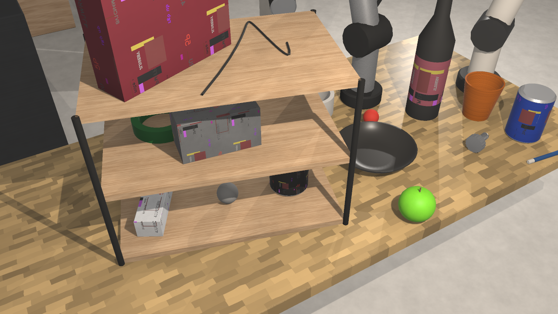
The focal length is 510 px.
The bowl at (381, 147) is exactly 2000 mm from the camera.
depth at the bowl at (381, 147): 2000 mm
